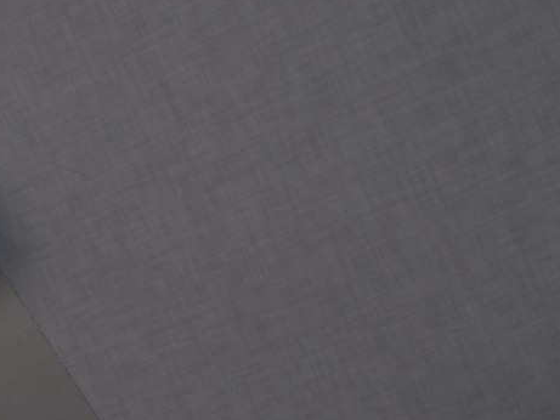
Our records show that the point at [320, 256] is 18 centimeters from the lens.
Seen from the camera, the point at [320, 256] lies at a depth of 18 centimeters.
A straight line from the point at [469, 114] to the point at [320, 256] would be 6.3 centimeters long.
